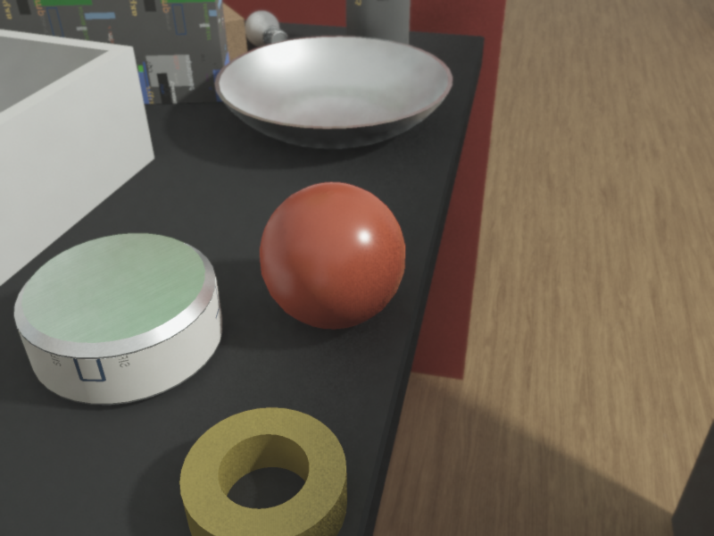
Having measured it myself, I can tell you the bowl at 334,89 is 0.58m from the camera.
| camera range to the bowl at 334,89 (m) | 0.58 |
